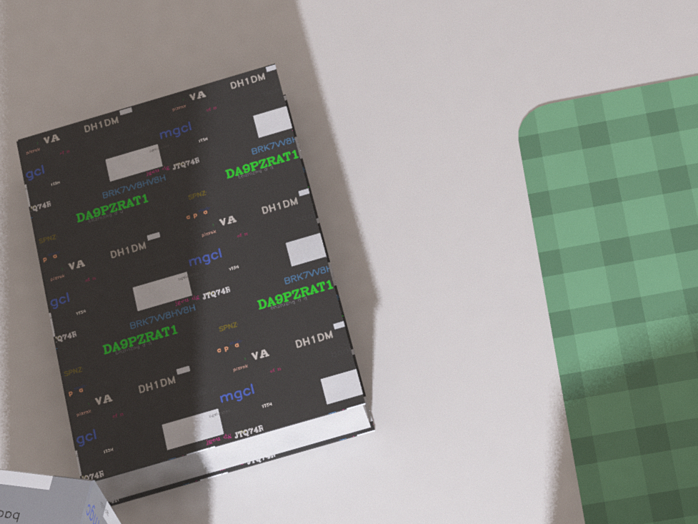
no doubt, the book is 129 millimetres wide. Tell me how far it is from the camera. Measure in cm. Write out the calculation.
Actual size = 12.9 cm, as given
Edges: (50, 322), (326, 249)
Size in the image = √((326 − 50)² + (322 − 249)²) = 285 px
Focal length ≈ 2460 px
Depth = focal length × actual size / size in the image = 2460 × 12.9 / 285 = 111.3 cm
